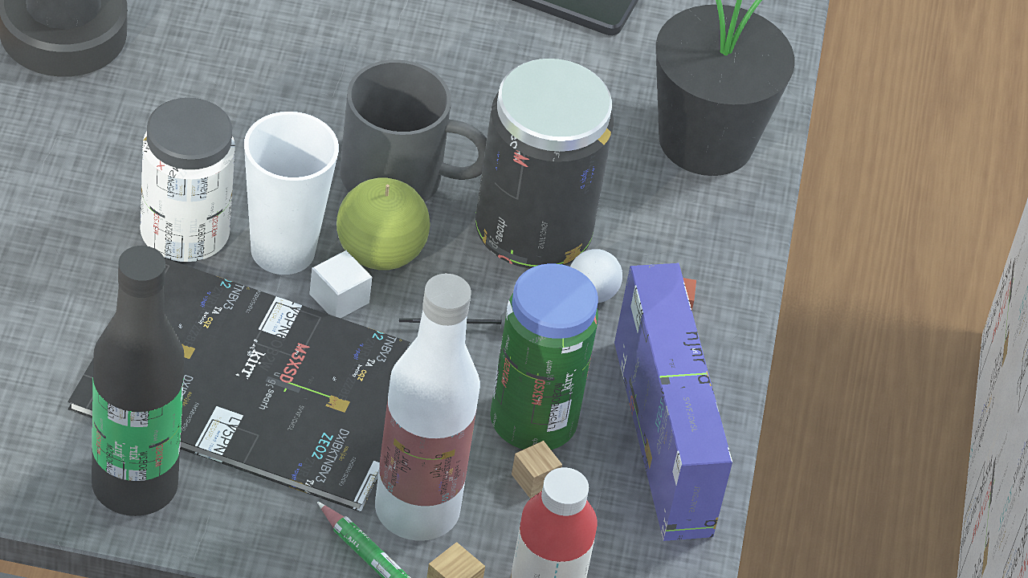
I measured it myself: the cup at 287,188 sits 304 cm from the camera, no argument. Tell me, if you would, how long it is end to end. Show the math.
Depth = 304.0 cm (given)
Edge pixels: (291, 111), (291, 274)
Span in pixels = 274 - 111 = 163 px
Focal length ≈ 3250 px
Actual span = depth · span in pixels / focal length = 304.0 · 163 / 3250 = 15.2 cm
